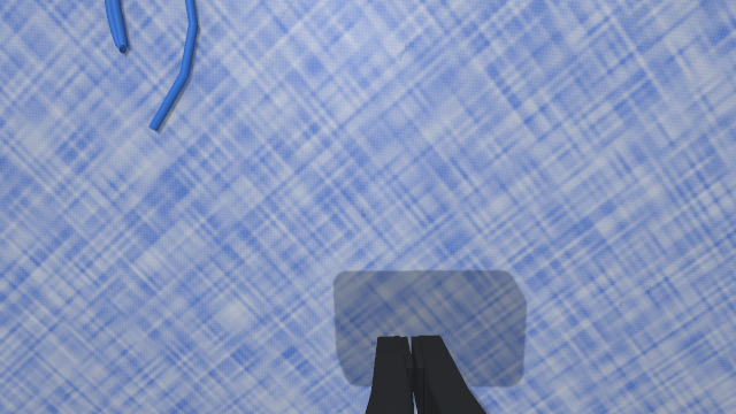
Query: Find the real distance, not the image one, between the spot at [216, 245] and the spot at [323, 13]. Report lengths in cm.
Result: 9.8 cm
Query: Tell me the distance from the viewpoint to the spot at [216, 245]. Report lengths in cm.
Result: 12.5 cm
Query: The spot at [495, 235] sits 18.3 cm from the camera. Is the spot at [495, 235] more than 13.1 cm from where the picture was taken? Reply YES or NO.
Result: YES
